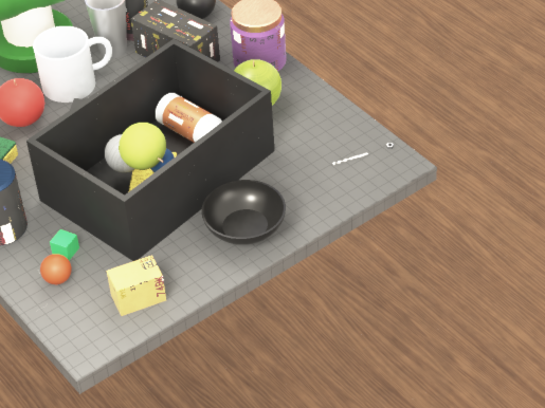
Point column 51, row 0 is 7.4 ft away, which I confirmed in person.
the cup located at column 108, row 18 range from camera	7.4 ft
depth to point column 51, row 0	7.4 ft
